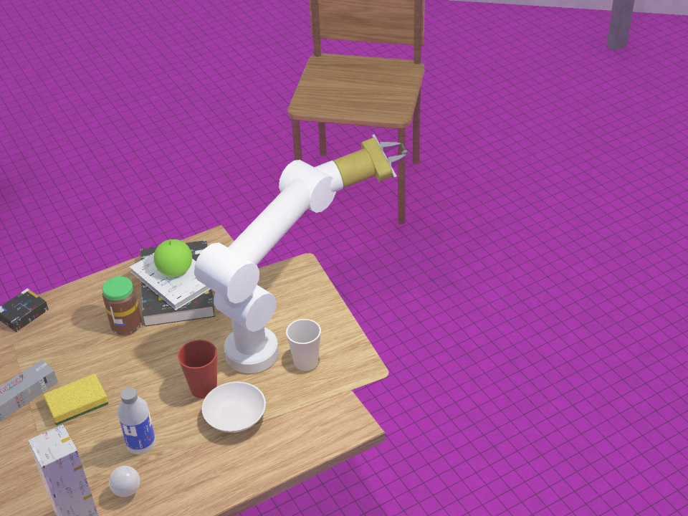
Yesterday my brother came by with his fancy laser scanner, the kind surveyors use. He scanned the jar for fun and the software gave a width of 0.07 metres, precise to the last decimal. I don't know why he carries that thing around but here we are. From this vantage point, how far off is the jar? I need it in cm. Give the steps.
True size = 7.0 cm (from the question)
Edges: (106, 309), (137, 301)
Size in pixels = sqrt((137 - 106)^2 + (309 - 301)^2) = 32 px
Focal length: about 1040 px
Distance = focal length * true size / size in pixels = 1040 * 7.0 / 32 = 227.5 cm
